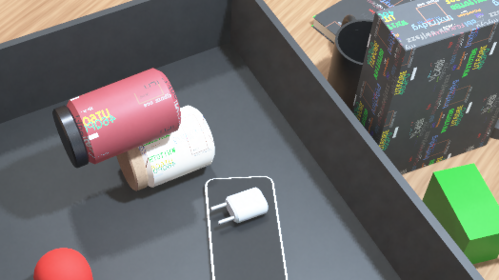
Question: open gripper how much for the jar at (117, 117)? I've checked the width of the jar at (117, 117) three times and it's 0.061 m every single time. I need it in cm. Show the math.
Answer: Actual size: about 6.1 cm (given)
No estimate is needed, so the answer is 6.1 cm.
